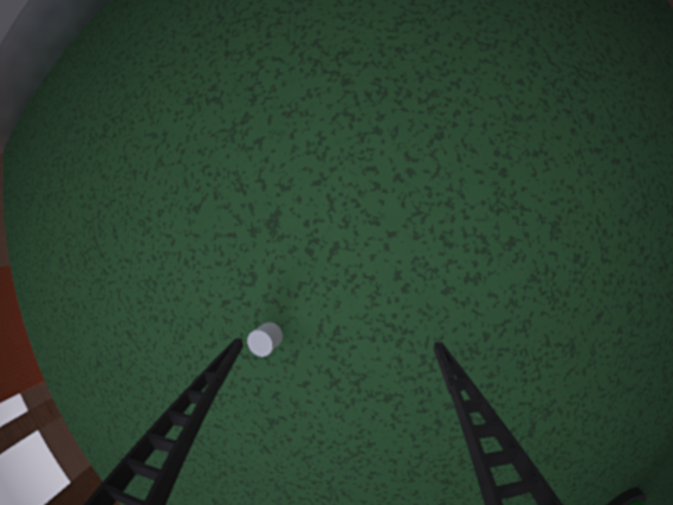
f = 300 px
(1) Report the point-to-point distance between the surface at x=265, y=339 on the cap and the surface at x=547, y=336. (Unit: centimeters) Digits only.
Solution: 20
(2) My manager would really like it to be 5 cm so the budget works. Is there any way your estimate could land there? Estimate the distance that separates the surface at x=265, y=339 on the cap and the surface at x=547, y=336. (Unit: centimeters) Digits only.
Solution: 20
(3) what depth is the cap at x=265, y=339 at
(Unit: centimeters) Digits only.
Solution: 18.7
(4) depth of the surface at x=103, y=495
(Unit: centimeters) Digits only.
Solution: 4.9
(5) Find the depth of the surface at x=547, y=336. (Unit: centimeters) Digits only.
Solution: 17.1
